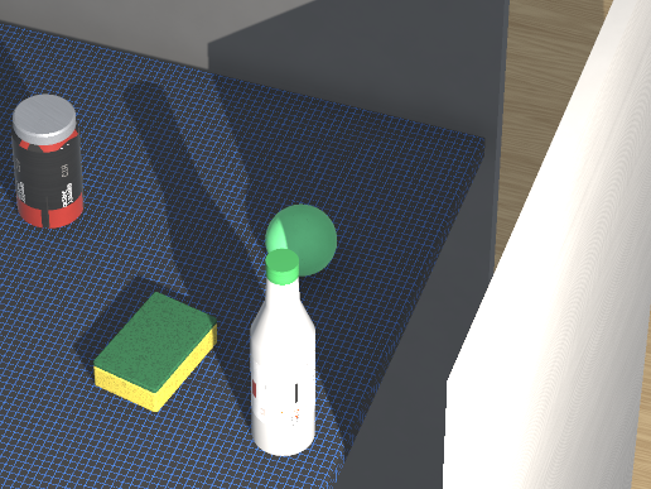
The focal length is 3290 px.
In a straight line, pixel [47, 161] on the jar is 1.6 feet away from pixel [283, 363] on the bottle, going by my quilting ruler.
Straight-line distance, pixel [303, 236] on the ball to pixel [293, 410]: 1 foot.
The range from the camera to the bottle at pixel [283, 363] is 12.6 feet.
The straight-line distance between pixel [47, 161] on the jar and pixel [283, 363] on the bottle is 1.6 feet.
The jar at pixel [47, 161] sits 13.6 feet from the camera.
